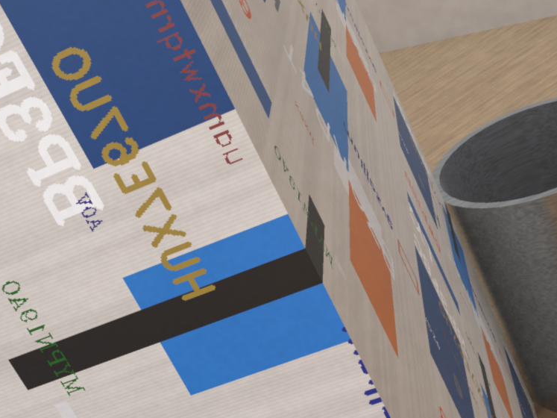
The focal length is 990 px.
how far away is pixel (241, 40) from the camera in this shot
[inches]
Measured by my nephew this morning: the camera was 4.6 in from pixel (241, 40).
4.6 in

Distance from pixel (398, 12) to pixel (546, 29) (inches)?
22.5 in

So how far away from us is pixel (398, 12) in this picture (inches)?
134.7 in

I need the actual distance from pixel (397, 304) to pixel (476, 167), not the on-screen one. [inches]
7.9 in

